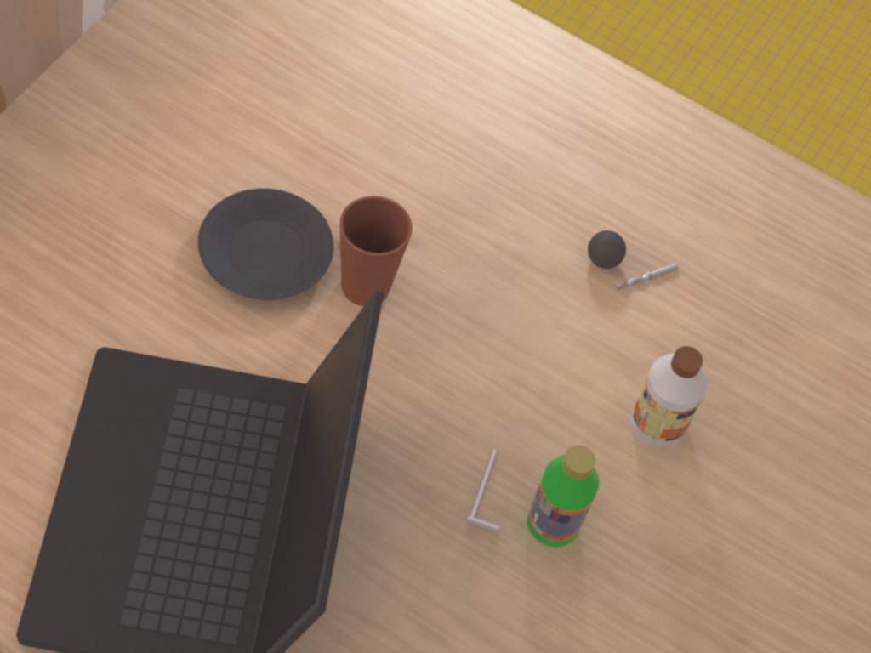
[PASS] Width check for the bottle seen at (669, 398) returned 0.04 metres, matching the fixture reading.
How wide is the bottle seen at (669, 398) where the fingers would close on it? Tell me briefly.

0.04 metres

